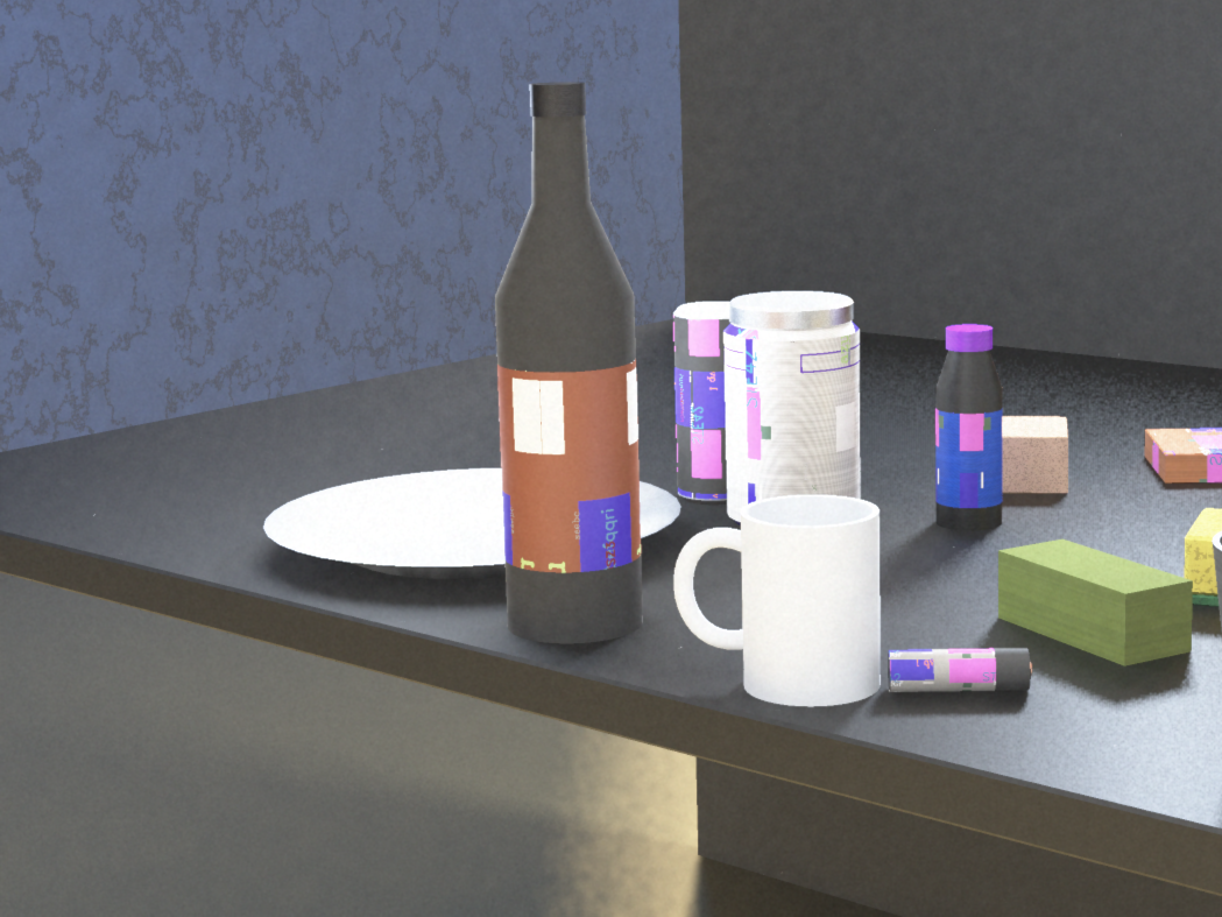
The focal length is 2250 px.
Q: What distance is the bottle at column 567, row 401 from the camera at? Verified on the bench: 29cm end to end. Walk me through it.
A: Real size ≈ 29.0 cm (as stated)
Opposite edges: (558, 82), (574, 642)
Size in pixels = √((574 - 558)² + (642 - 82)²) = 560 px
Depth = focal length × real size / size in pixels = 2250 × 29.0 / 560 = 116.5 cm
